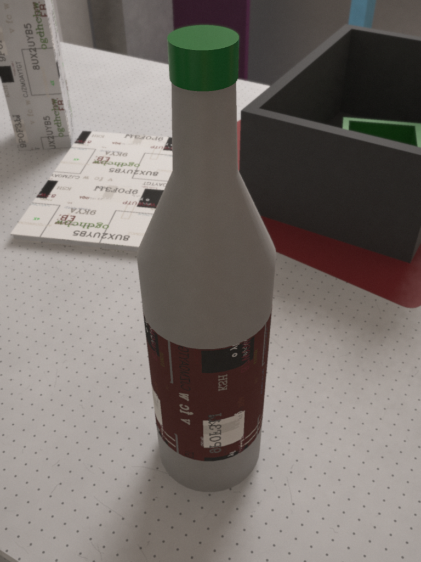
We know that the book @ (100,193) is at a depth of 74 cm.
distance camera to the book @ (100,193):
74 cm
